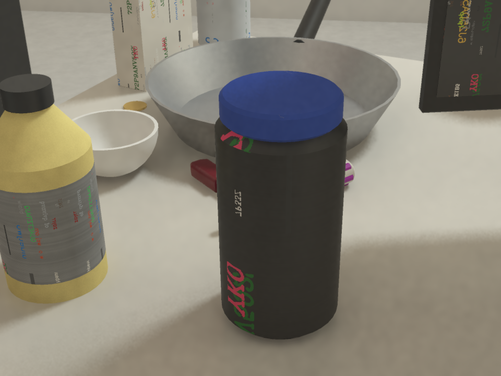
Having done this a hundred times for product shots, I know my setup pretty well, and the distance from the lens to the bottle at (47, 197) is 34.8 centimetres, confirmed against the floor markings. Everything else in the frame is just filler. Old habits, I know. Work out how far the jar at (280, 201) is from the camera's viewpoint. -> about 30.7 centimetres
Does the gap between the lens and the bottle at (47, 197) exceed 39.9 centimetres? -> no
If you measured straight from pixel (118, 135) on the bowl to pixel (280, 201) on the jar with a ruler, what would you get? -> about 24.7 centimetres
